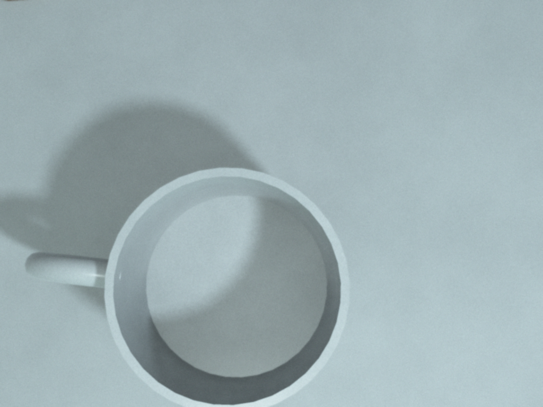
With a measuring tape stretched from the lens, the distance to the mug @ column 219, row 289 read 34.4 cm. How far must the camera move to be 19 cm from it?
15.4 cm
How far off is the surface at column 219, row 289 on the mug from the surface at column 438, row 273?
9.4 cm
